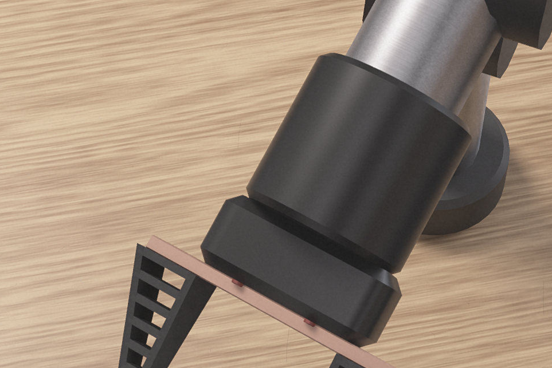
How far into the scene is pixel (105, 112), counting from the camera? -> The z-distance from the camera to pixel (105, 112) is 102.1 centimetres.
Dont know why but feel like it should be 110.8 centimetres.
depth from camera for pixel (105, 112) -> The camera is separated from pixel (105, 112) by 102.1 centimetres.
